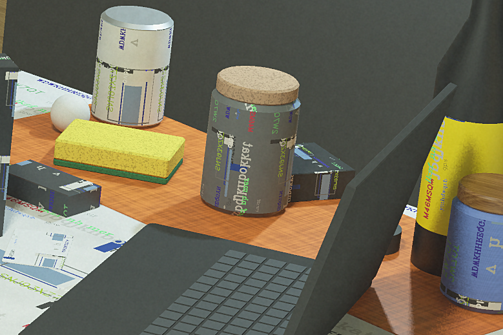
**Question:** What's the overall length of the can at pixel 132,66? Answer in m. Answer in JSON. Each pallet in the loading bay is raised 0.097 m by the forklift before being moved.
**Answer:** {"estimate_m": 0.12}

